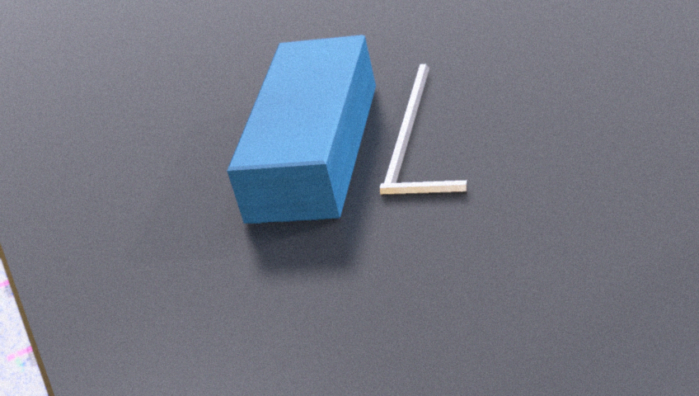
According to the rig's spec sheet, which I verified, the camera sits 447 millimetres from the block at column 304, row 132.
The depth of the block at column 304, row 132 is 447 millimetres.
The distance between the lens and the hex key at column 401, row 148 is 466 millimetres.
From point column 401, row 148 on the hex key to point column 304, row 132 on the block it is 42 millimetres.
